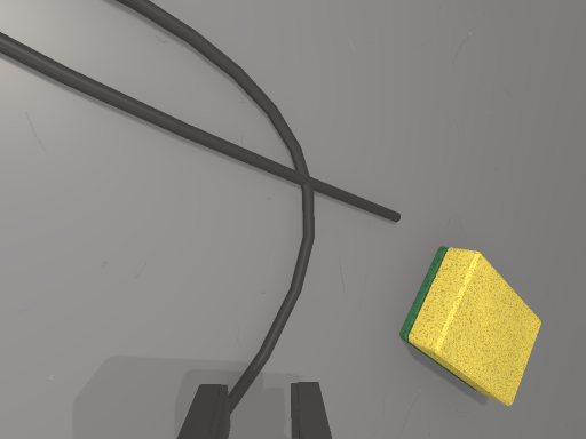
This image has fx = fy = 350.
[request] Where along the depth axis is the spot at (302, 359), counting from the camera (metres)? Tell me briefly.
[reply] Maybe 0.19 m.
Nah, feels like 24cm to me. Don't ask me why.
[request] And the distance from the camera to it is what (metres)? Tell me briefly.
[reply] The depth is 0.19 m.
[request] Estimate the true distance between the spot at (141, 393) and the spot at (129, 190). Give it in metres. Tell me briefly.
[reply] Approximately 0.086 m.
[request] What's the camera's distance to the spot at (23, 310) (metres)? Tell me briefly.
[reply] The depth is 0.126 m.
